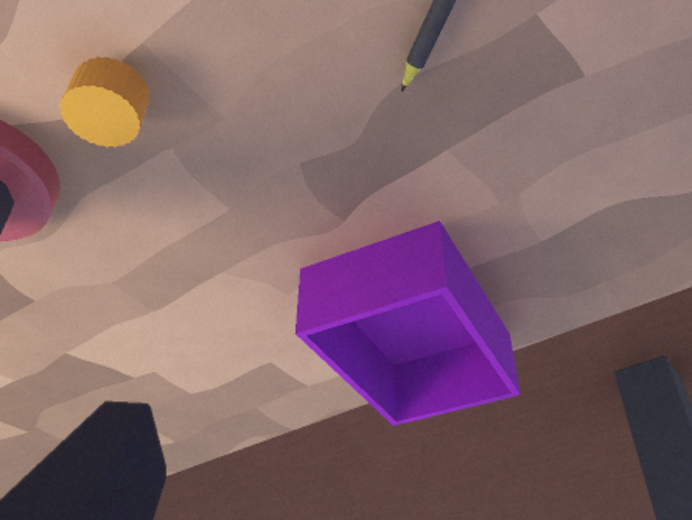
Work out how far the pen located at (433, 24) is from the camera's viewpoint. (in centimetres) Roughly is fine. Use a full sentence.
The camera is separated from the pen located at (433, 24) by 31 cm.
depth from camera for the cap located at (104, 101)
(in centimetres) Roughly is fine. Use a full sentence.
Along the camera's viewing axis, the cap located at (104, 101) is 33 cm out.
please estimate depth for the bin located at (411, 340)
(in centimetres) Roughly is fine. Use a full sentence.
The distance from the camera to the bin located at (411, 340) is 53 cm.
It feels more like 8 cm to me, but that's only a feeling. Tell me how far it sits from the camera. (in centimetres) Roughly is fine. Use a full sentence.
The camera sees the bin located at (411, 340) at a depth of 53 cm.
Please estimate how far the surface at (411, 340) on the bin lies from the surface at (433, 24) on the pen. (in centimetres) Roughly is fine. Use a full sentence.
As the crow flies, the surface at (411, 340) on the bin to the surface at (433, 24) on the pen is 28 cm.
